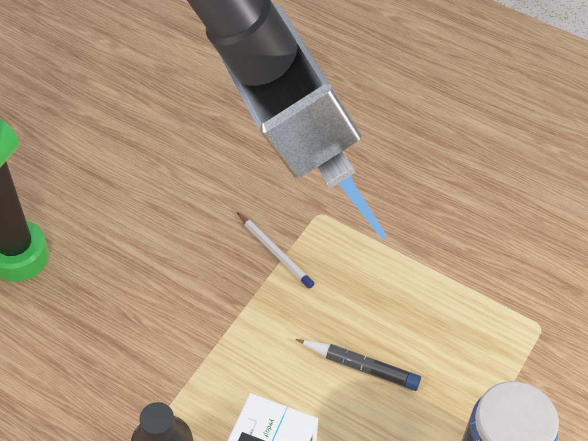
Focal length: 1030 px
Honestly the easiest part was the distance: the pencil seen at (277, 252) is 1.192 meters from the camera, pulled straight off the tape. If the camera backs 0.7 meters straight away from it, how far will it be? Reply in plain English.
That comes to 1.892 meters.
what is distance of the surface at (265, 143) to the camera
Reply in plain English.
Seen from the camera, the surface at (265, 143) lies at a depth of 1.302 meters.
